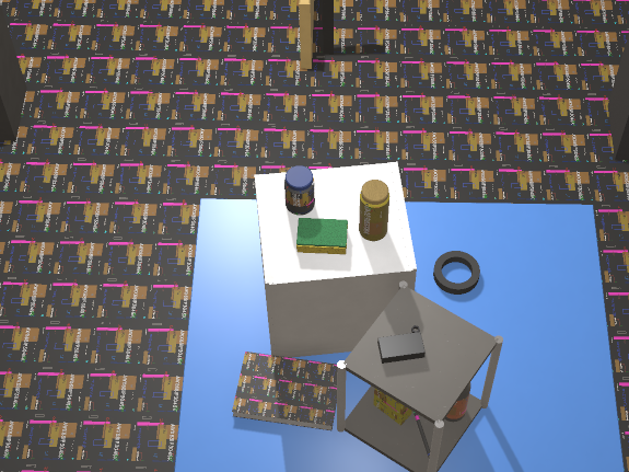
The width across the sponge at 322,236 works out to 0.1 m.
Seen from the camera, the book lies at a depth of 2.82 m.
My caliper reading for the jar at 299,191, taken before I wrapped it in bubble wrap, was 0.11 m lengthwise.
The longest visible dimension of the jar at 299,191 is 0.11 m.
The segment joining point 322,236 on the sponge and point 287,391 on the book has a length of 0.39 m.
